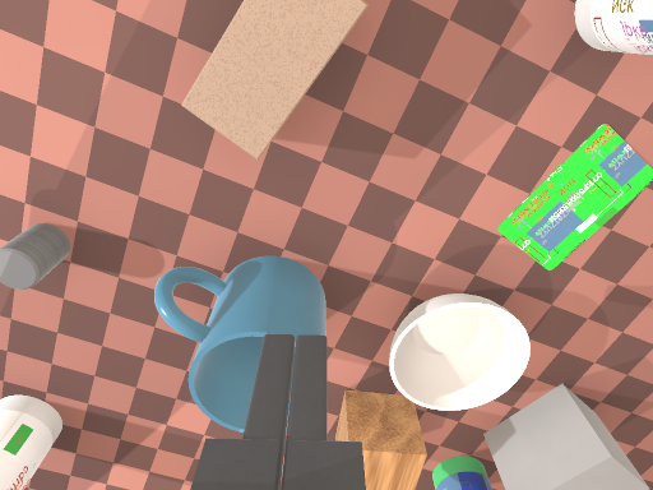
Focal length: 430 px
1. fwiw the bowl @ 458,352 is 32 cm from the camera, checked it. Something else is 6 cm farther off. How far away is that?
Going by the figure you gave, it's 38 cm.
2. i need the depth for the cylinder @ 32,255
24.6 cm.
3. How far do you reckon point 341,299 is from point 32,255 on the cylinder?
19 cm
